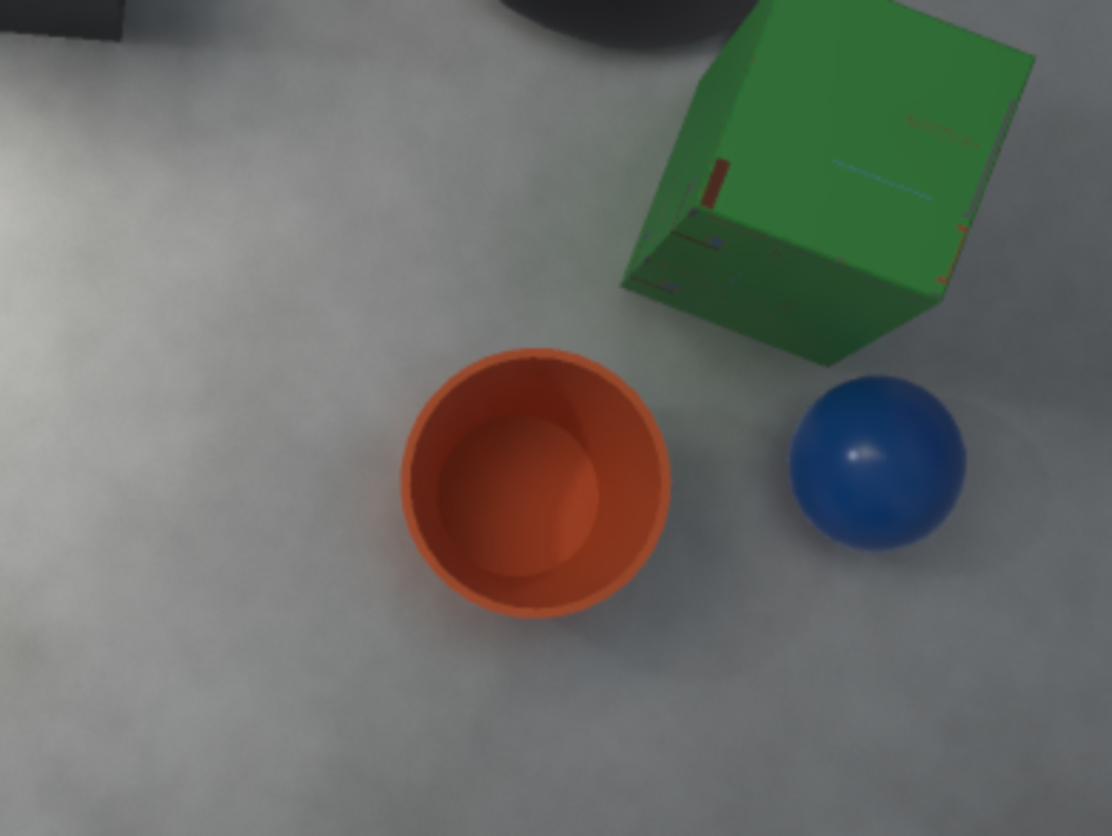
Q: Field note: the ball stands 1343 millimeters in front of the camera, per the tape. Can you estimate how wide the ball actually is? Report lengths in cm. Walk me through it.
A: Depth = 134.3 cm (from the question)
Edge pixels: (788, 465), (965, 465)
Size in the image = 965 - 788 = 177 px
Focal length ~ 4280 px
True size = depth * size in the image / focal length = 134.3 * 177 / 4280 = 5.6 cm
